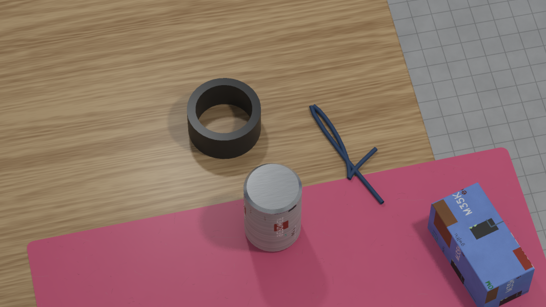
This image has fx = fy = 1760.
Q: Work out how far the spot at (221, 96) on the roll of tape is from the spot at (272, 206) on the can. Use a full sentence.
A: Measured point to point, the spot at (221, 96) on the roll of tape and the spot at (272, 206) on the can are 0.25 m apart.
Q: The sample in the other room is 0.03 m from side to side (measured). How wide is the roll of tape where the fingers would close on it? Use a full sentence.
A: The width of the roll of tape is 0.1 m.
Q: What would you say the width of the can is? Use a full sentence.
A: Width-wise, the can comes in at 0.07 m.
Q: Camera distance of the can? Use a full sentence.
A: The depth of the can is 2.2 m.
